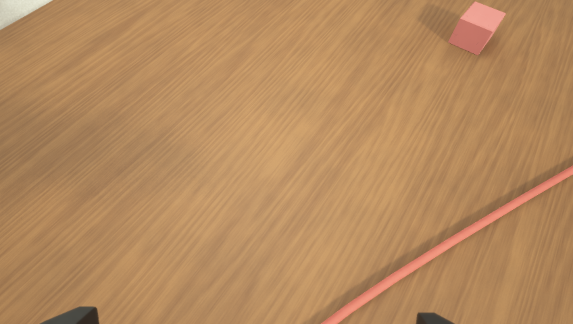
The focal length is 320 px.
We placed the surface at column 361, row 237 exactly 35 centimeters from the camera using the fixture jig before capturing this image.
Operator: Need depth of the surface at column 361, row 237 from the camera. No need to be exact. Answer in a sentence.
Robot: The camera sees the surface at column 361, row 237 at a depth of 35 centimeters.
